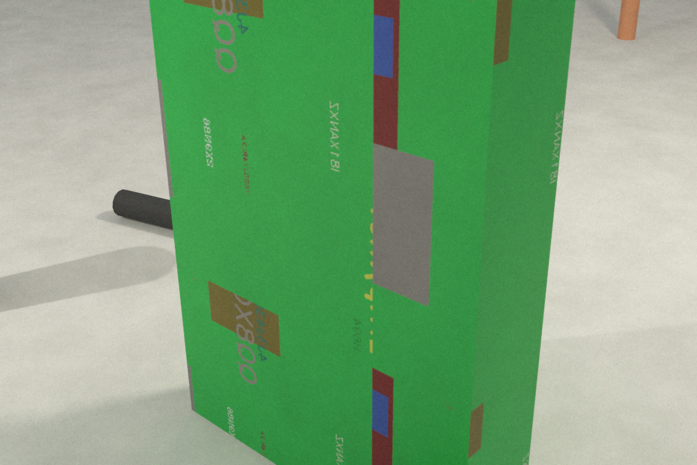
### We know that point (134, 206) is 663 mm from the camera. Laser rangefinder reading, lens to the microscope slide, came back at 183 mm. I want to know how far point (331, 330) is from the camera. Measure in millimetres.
359mm.

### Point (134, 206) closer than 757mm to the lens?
Yes.

